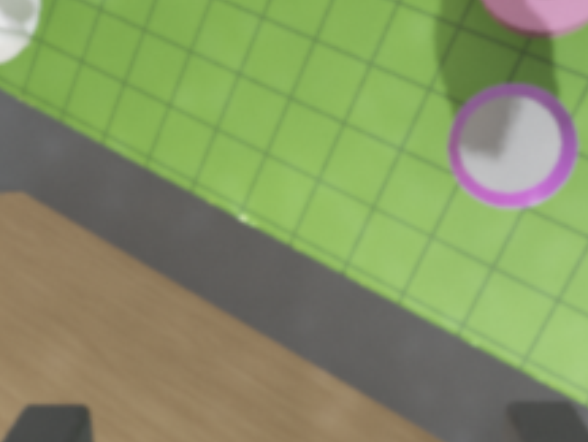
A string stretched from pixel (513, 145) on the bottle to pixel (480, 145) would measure 10 millimetres.
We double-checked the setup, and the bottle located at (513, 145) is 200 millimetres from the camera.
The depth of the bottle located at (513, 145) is 200 millimetres.
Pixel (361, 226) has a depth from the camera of 324 millimetres.
